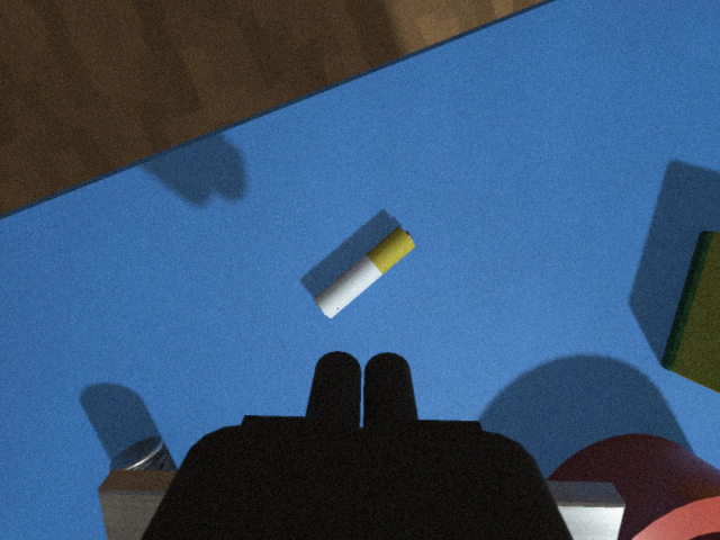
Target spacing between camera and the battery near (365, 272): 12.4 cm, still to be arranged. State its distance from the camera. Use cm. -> around 18.3 cm
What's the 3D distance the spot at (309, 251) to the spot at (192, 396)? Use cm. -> around 7.4 cm
